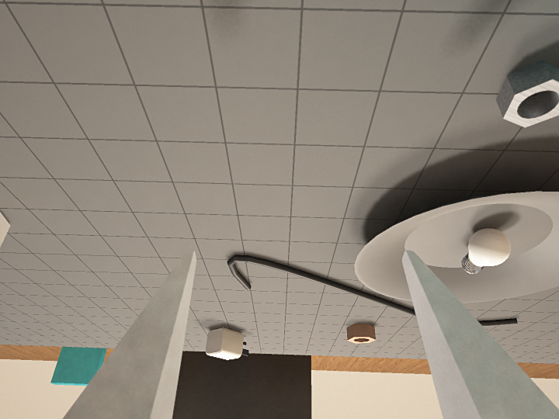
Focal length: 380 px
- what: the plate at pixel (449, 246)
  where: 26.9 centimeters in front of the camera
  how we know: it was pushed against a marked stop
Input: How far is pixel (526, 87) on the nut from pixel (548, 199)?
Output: 7.8 centimeters
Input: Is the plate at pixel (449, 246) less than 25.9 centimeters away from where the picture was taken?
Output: no
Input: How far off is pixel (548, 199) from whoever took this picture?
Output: 19.6 centimeters
